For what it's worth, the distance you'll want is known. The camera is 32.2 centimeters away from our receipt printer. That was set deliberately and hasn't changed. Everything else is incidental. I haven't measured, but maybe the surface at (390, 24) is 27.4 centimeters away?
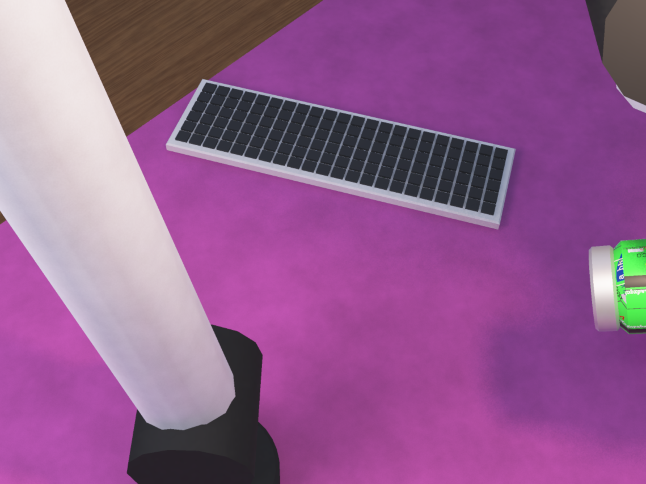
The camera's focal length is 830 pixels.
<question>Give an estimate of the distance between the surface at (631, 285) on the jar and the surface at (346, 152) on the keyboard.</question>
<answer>About 59.3 centimeters.</answer>
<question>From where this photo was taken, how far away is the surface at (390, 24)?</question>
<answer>About 124.7 centimeters.</answer>
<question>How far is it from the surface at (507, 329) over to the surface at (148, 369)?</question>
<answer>About 49.9 centimeters.</answer>
